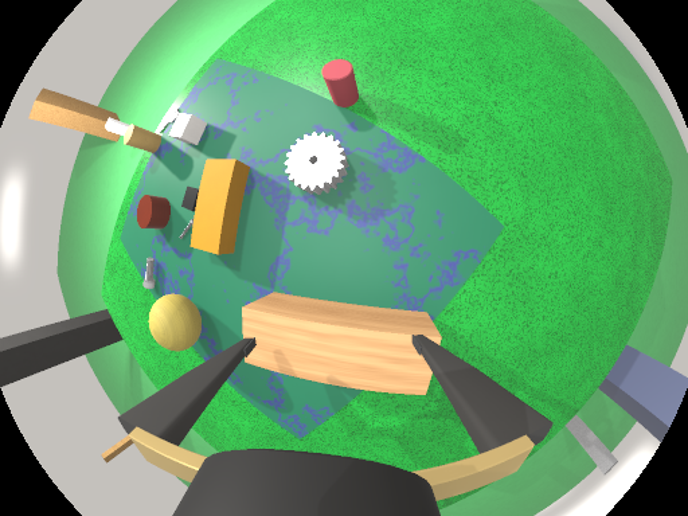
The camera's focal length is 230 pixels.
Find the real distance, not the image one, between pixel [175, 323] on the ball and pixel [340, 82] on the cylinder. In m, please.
0.272 meters

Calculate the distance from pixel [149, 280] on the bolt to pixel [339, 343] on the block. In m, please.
0.285 meters

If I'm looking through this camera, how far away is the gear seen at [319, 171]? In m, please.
0.178 meters

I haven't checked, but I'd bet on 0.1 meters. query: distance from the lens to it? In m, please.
0.178 meters

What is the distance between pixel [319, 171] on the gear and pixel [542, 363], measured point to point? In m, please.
0.315 meters

